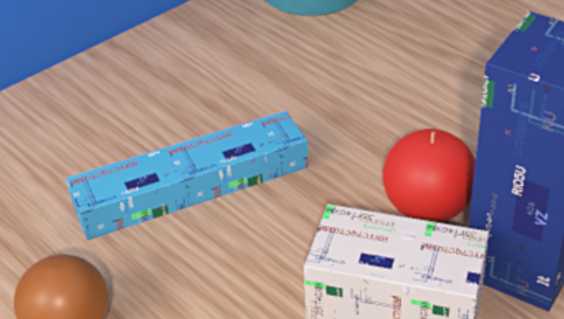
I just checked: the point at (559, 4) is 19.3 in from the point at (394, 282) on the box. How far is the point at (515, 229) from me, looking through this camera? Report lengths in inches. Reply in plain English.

It's 28.1 in away.

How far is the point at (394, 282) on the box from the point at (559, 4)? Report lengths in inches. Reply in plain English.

19.3 in, as you mentioned.

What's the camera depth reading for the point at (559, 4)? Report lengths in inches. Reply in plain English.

The depth is 41.3 in.

